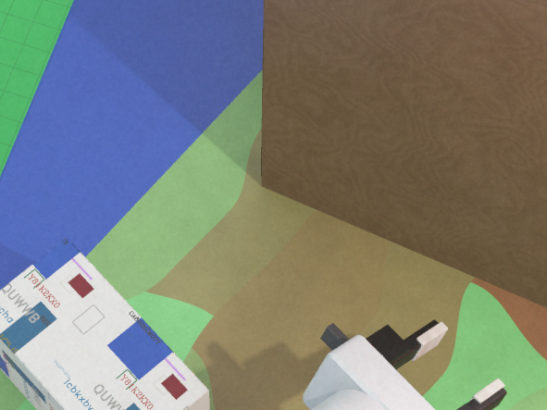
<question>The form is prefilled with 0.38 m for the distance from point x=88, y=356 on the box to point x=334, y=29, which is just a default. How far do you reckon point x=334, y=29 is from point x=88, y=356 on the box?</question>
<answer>About 0.25 m, straight-line.</answer>
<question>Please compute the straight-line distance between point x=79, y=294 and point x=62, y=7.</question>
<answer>About 1.09 m apart.</answer>
